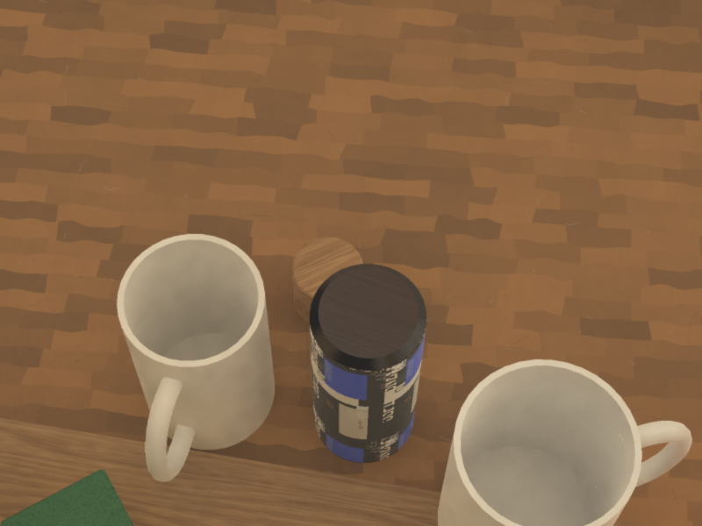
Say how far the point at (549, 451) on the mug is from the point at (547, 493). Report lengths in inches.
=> about 0.9 inches
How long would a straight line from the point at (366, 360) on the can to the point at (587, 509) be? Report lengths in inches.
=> about 6.8 inches
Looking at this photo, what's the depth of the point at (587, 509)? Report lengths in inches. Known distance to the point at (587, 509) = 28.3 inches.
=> 28.3 inches
